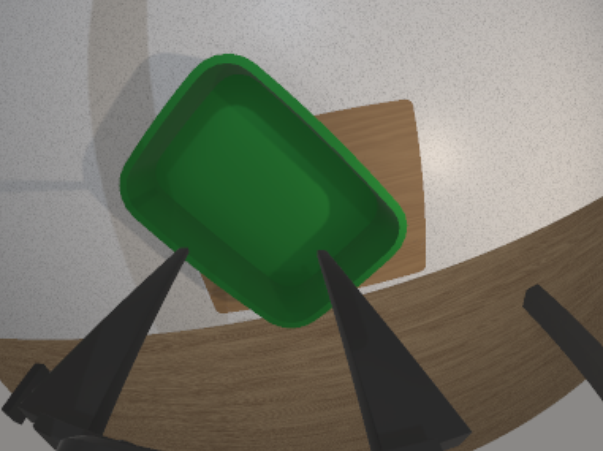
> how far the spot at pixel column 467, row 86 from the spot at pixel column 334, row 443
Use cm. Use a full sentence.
Measured point to point, the spot at pixel column 467, row 86 and the spot at pixel column 334, row 443 are 275.4 cm apart.
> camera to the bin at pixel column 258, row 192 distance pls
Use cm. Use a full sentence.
The camera sees the bin at pixel column 258, row 192 at a depth of 29.2 cm.
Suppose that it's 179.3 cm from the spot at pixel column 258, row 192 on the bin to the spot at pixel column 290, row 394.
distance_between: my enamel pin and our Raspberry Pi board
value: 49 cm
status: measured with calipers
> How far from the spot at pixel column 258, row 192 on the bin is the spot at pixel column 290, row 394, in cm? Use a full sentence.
The 3D distance between the spot at pixel column 258, row 192 on the bin and the spot at pixel column 290, row 394 comes to 179.3 cm.
